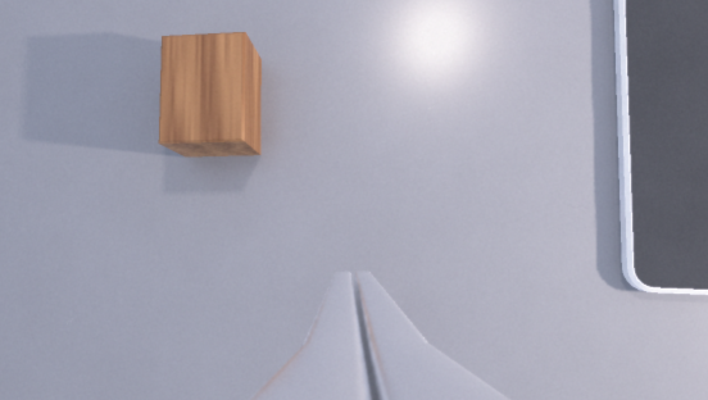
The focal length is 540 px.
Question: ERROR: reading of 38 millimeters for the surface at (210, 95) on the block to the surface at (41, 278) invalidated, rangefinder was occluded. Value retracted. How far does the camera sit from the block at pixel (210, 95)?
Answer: 225 millimeters.

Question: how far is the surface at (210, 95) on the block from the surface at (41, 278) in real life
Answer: 128 millimeters.

